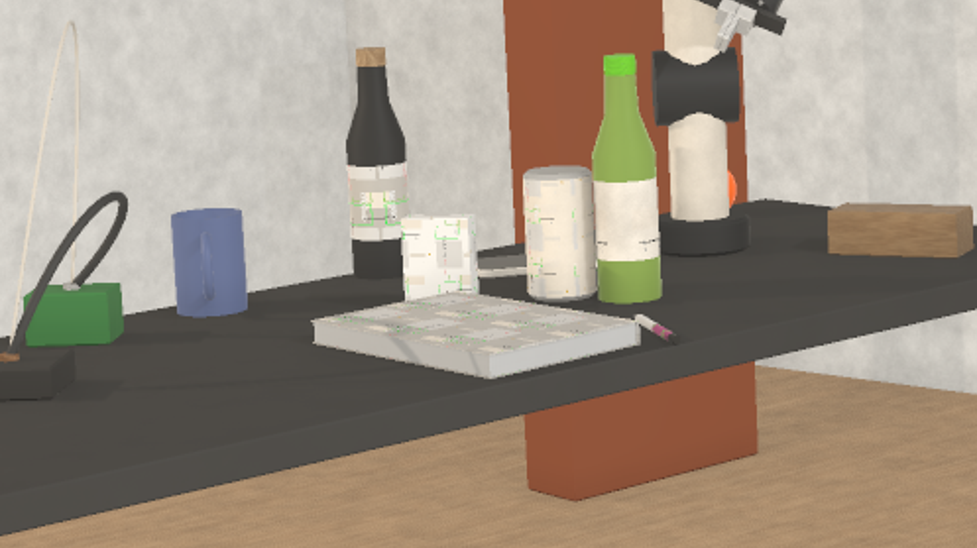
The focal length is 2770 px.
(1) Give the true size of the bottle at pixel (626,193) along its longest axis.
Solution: 23 cm
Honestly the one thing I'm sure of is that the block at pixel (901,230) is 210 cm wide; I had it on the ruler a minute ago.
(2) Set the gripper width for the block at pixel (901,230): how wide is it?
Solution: About 5 cm, going by the photo. Is 210 cm a typo?
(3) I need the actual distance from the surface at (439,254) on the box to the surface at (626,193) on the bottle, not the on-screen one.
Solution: 18 cm
